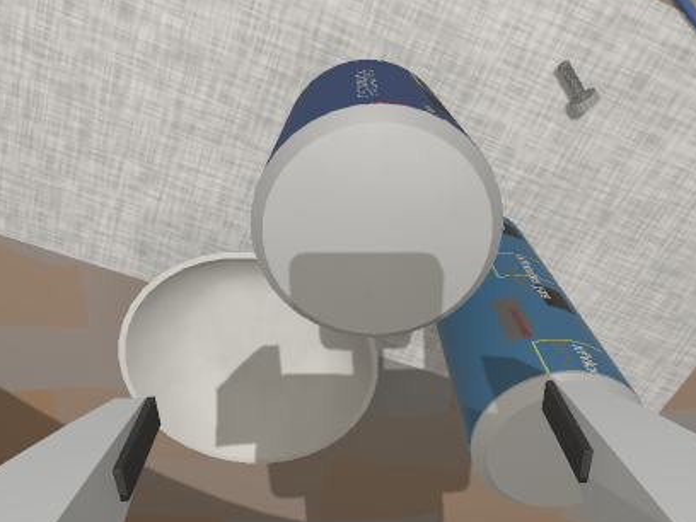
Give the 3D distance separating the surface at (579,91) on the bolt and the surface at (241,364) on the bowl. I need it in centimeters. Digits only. 21.8
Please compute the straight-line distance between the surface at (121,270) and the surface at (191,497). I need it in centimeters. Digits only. 16.7
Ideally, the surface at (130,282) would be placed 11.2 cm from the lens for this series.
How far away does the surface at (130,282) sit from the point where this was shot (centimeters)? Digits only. 29.1
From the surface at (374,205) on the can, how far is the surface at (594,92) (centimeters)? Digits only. 14.1
